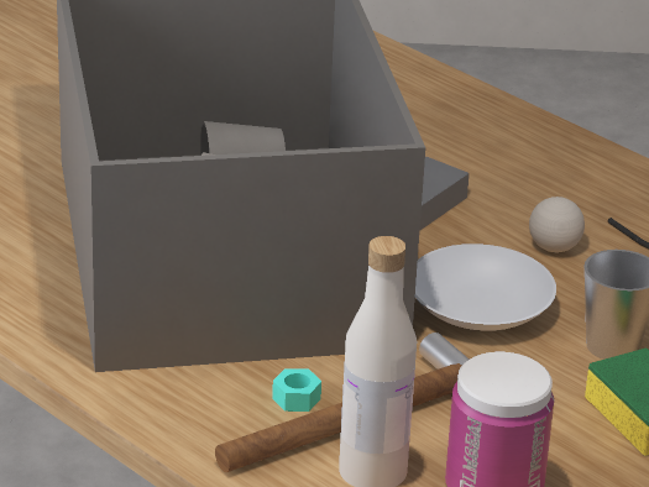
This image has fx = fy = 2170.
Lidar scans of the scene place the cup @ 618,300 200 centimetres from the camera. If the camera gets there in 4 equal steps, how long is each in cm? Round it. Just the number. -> 50
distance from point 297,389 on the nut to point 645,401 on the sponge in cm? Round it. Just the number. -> 31
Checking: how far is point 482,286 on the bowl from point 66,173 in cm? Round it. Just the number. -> 45
